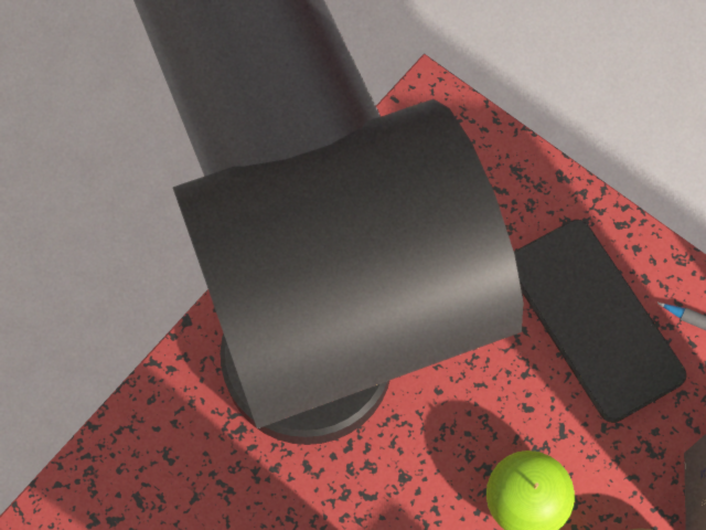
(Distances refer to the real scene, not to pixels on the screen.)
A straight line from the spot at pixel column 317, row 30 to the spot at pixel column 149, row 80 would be 1618 mm long.
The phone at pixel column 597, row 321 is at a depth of 975 mm.
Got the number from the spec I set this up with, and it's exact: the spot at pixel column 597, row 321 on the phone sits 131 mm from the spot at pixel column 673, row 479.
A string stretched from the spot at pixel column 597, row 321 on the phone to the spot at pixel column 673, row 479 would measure 131 mm.
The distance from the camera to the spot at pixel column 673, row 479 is 939 mm.
